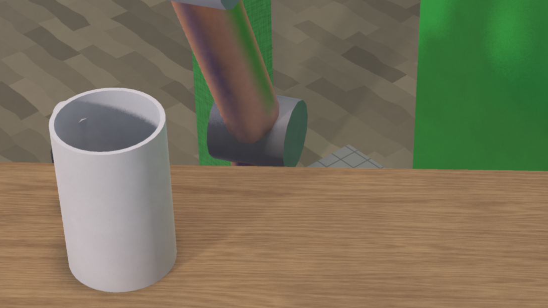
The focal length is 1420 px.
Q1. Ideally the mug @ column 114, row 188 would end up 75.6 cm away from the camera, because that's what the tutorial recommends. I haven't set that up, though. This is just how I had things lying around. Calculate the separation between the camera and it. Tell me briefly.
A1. In camera coordinates, the mug @ column 114, row 188 has a depth of 83.7 cm.

